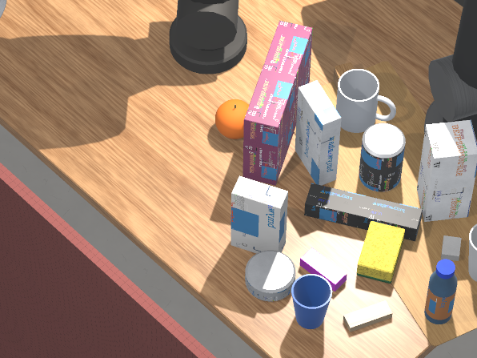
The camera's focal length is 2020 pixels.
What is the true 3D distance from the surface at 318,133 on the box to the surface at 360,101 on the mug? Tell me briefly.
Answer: The distance is about 0.14 m.
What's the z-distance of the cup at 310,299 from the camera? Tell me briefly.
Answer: 3.39 m or so.
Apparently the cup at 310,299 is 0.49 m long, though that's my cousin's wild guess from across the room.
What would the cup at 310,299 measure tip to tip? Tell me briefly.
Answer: My estimate is 0.09 m.
